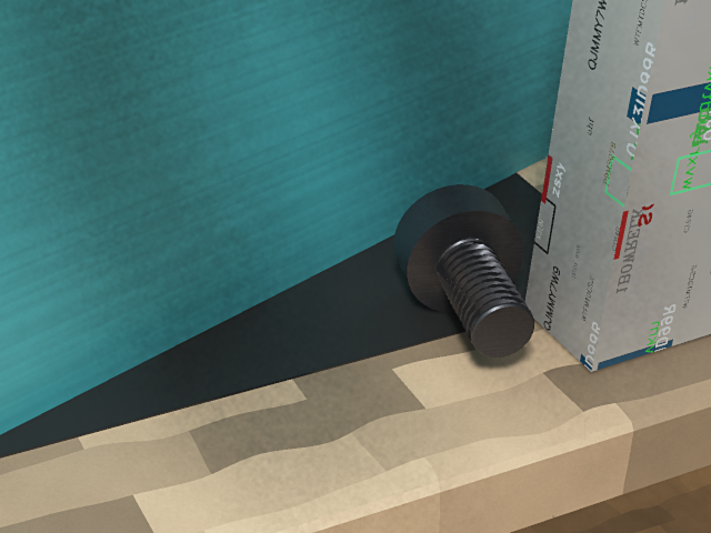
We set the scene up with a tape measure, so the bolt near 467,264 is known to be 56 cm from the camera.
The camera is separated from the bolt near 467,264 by 56 cm.
